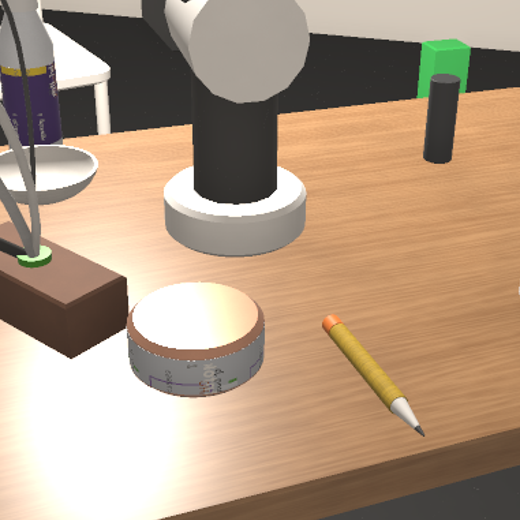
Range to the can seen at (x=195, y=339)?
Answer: That's 57.3 centimetres.
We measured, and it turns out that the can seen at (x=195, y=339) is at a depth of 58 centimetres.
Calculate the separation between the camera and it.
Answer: That's 58 centimetres.
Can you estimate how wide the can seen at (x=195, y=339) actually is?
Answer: 8.3 centimetres wide.
